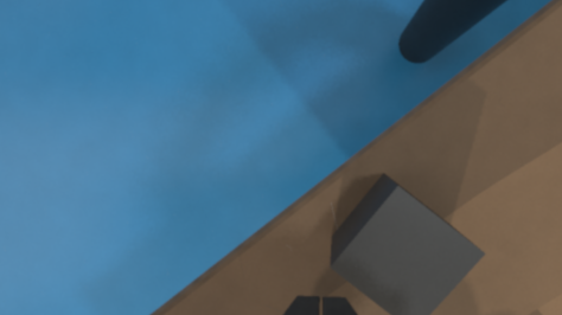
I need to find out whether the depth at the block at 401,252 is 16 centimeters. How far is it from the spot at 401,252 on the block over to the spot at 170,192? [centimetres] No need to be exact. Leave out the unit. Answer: 86
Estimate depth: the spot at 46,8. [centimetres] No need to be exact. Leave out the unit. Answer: 93
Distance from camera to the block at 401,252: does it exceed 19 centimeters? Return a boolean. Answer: false
